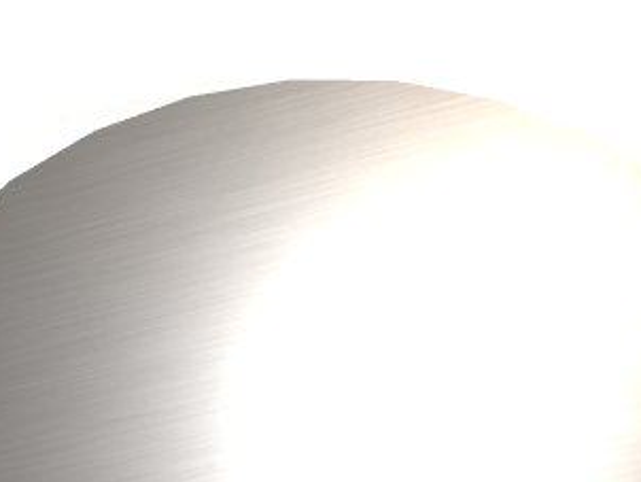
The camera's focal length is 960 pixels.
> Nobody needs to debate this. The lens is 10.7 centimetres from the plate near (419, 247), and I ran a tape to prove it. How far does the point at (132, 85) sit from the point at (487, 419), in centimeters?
Around 5.5 centimetres
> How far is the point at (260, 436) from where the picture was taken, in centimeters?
Around 11.7 centimetres
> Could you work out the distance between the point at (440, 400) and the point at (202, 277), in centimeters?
Around 3.1 centimetres
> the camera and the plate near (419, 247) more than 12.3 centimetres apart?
No
